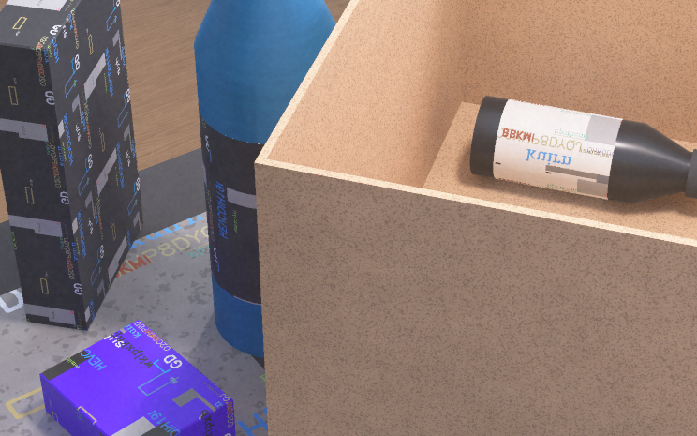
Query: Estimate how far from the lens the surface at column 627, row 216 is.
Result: The depth is 1.031 meters.
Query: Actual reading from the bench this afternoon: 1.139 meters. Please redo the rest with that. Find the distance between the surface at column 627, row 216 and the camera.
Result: Depth: 1.139 meters.
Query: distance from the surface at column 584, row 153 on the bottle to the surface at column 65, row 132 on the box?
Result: Straight line: 0.357 meters.
